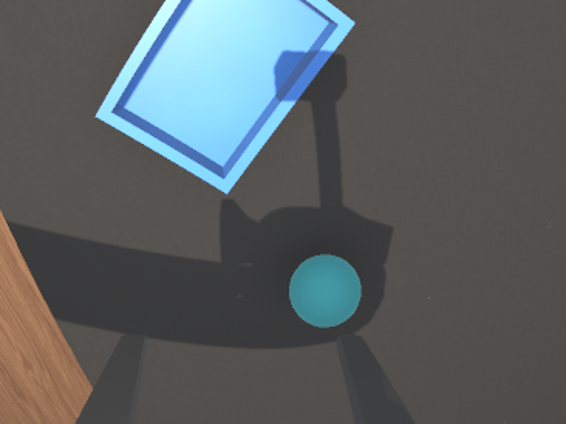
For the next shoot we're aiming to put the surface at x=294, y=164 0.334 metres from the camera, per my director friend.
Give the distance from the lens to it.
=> Looks like 0.351 metres.
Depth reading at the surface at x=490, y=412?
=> 0.529 metres.
